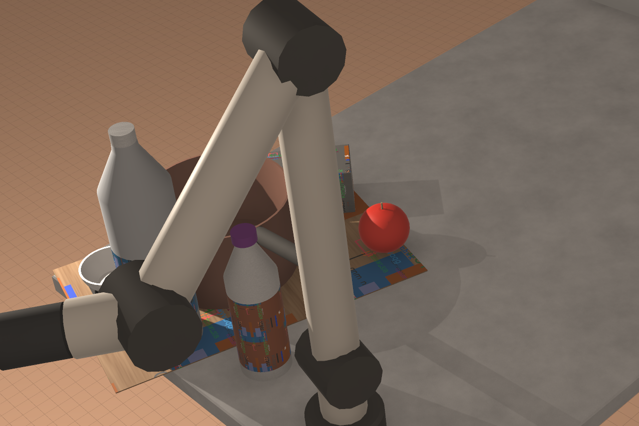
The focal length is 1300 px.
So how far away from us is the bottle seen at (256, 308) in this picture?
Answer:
1.5 metres.
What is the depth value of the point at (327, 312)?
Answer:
1.35 metres.
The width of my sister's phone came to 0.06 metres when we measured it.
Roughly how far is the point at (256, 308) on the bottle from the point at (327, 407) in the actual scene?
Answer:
0.15 metres.
